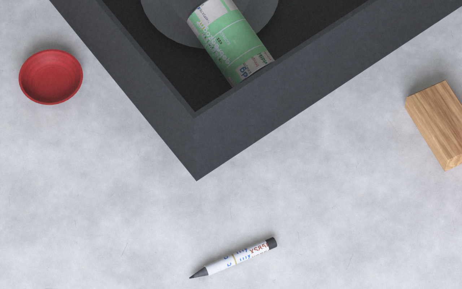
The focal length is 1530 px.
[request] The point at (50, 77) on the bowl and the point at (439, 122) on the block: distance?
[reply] It comes to 0.52 metres.
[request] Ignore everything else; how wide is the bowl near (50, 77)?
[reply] My estimate is 0.08 metres.
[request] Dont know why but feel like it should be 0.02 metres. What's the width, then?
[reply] Somewhere near 0.08 metres.
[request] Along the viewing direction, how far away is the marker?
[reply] Roughly 1.92 metres from the viewpoint.
